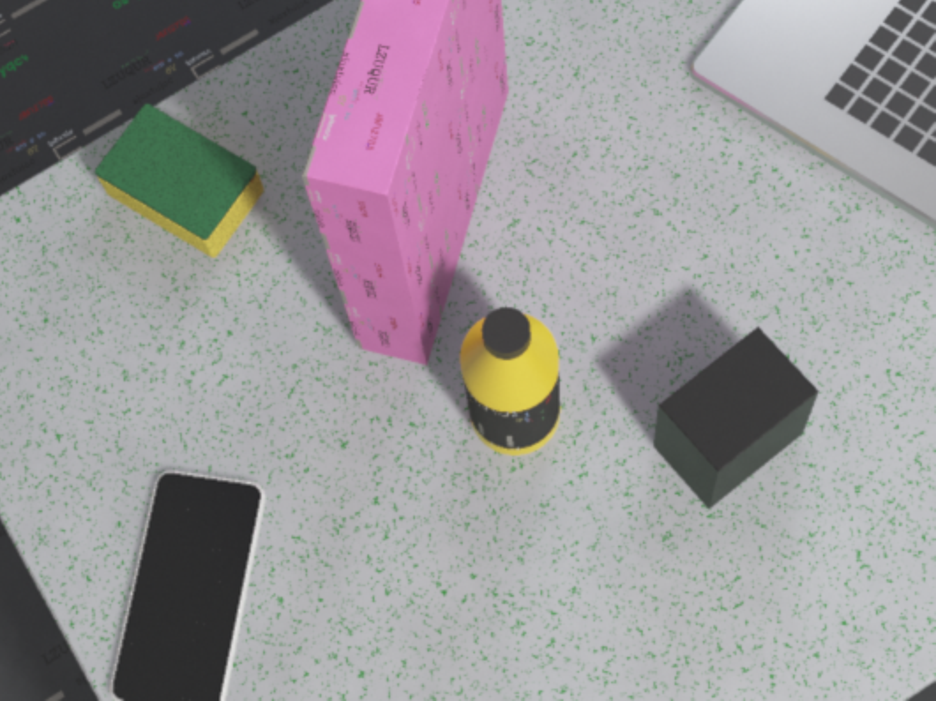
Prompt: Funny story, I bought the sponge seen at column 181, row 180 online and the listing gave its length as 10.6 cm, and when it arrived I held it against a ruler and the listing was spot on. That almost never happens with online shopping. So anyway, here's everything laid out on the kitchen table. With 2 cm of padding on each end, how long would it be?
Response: 14.6 cm

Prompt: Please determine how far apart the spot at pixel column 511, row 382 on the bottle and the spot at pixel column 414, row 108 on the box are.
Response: About 20.1 cm

